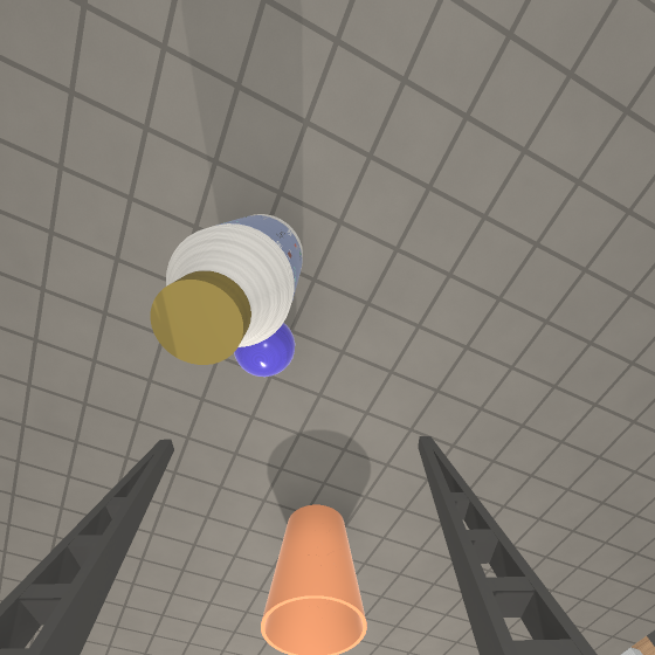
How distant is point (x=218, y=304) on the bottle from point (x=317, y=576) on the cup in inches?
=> 9.7 inches
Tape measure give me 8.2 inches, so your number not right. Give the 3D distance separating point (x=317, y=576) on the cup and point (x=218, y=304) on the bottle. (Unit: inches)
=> 8.2 inches
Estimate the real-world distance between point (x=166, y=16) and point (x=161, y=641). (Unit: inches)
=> 20.2 inches
